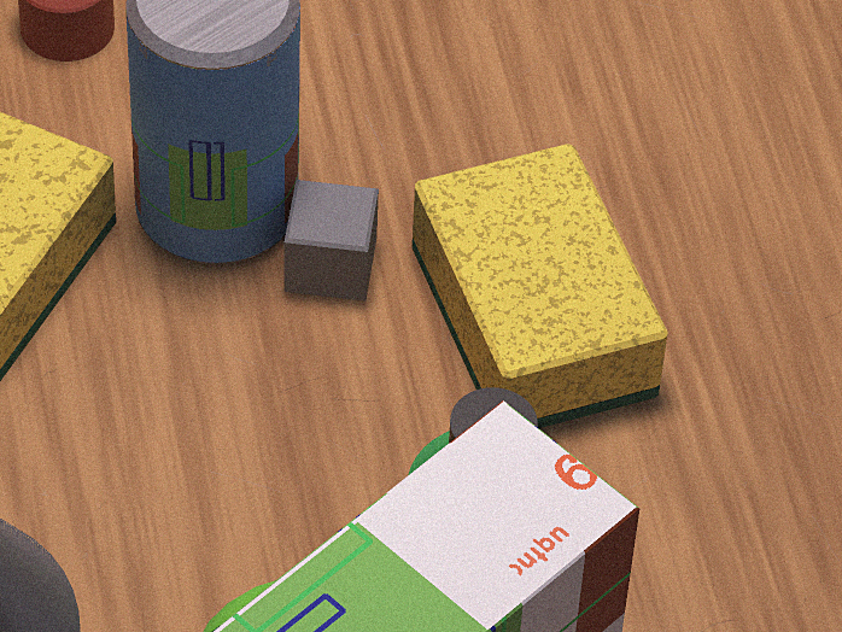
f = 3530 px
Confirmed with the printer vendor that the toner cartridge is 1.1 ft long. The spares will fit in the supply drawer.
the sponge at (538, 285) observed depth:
4.5 ft
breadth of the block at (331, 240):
0.1 ft
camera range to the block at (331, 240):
4.5 ft
